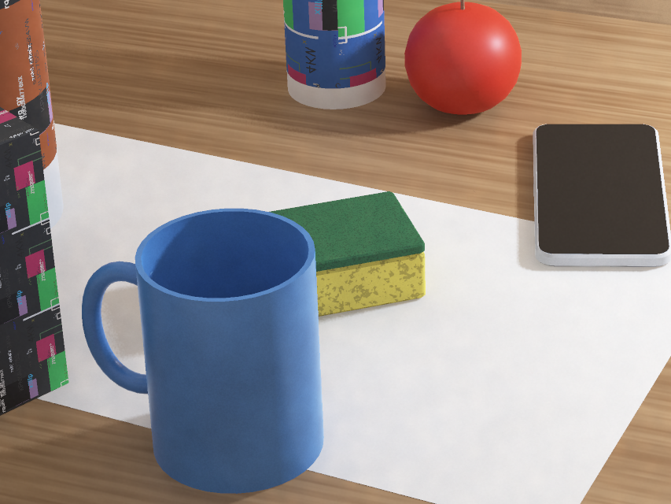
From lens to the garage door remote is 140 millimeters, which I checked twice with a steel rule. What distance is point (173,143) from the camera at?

Depth: 1376 millimeters.

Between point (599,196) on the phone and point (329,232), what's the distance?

About 179 millimeters, straight-line.

